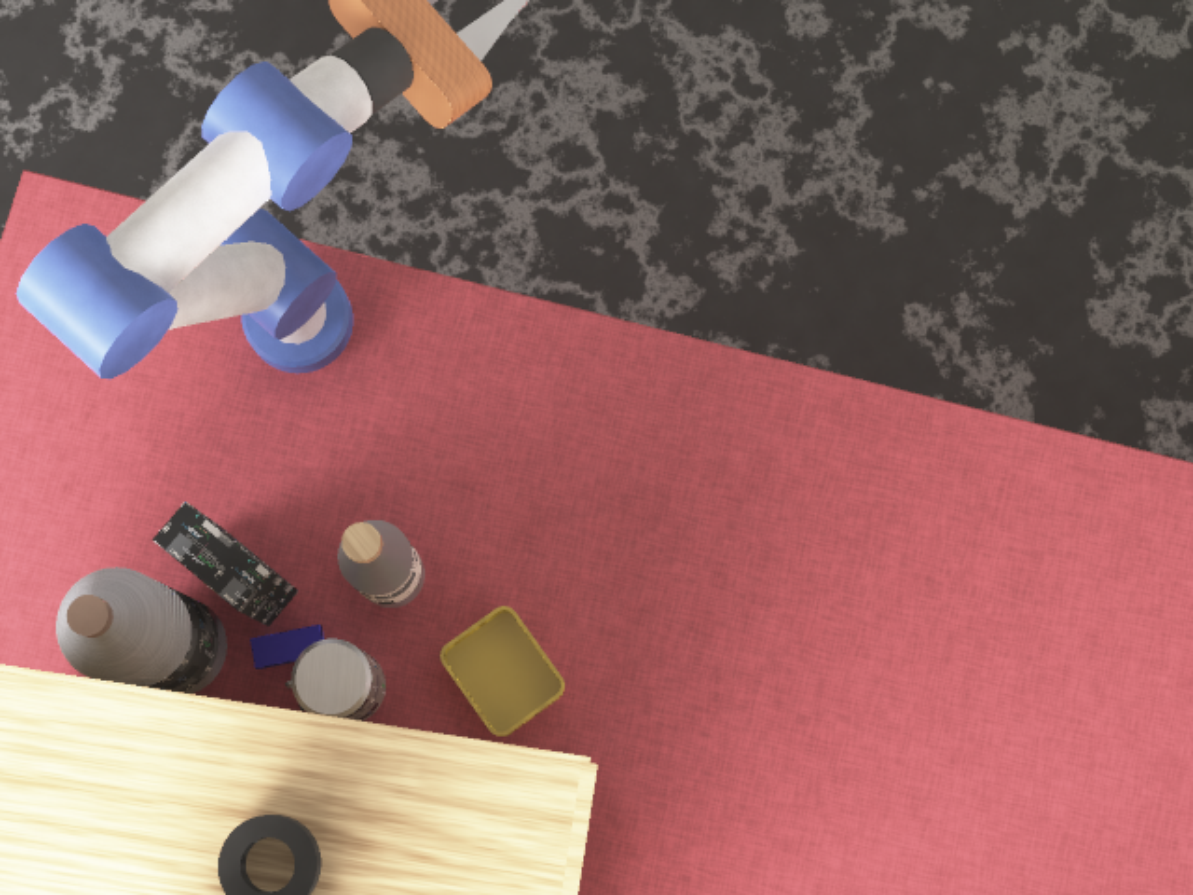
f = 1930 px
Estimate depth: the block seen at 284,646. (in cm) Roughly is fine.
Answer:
169 centimeters.
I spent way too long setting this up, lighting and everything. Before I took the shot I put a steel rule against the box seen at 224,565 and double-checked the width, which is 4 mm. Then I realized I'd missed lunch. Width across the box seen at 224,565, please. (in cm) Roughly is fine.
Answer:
4 mm can't be right. It looks like about 4 centimeters.
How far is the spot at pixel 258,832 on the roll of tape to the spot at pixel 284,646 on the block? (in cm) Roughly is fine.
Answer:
57 centimeters.
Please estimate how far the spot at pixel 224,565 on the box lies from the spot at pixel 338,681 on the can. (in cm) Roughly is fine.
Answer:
13 centimeters.
